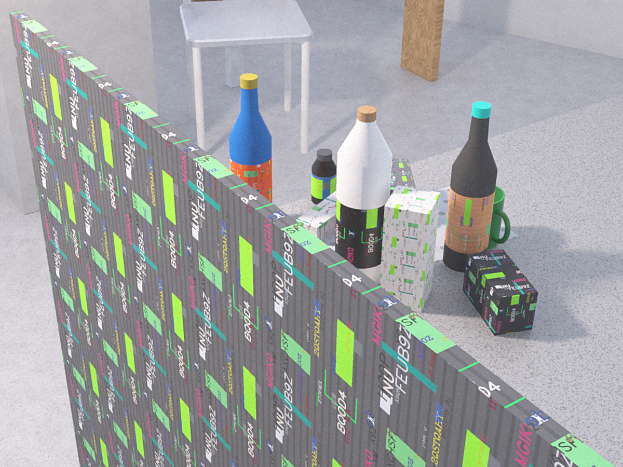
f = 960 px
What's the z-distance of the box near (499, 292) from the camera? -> about 150.1 cm
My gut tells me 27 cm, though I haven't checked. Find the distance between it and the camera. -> about 150.1 cm
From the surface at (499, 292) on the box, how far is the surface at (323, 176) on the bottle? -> about 47.8 cm
